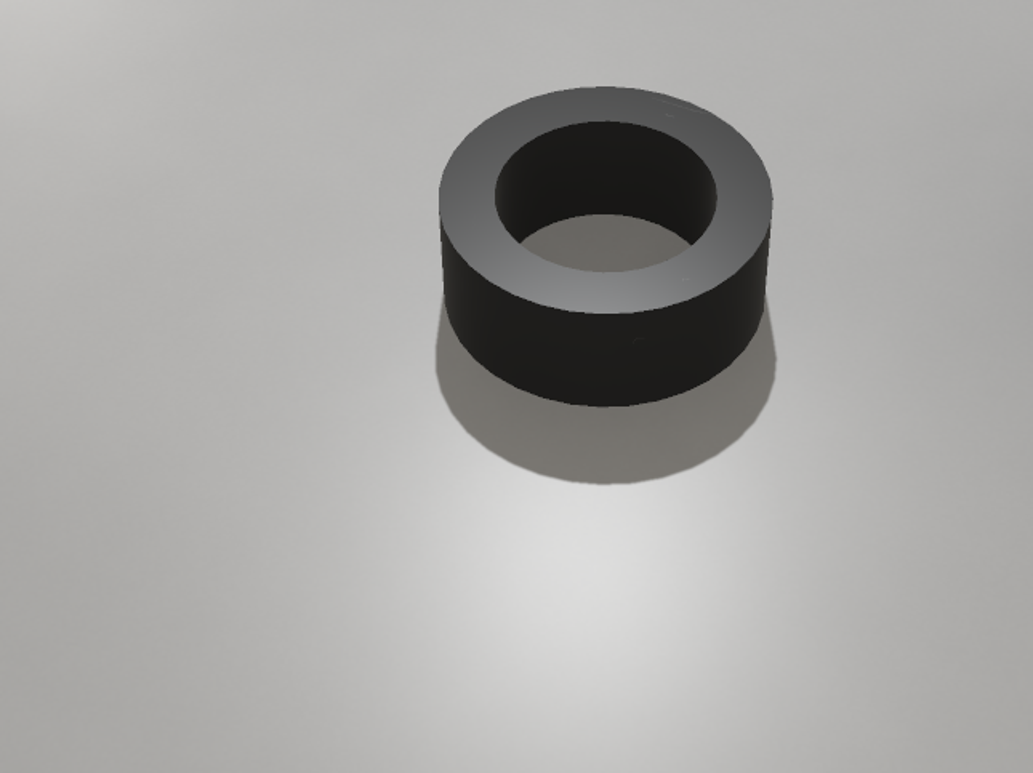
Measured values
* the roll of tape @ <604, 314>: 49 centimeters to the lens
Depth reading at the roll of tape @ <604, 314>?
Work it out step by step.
Depth: about 49.0 cm (from the question)
Answer: 49.0 cm
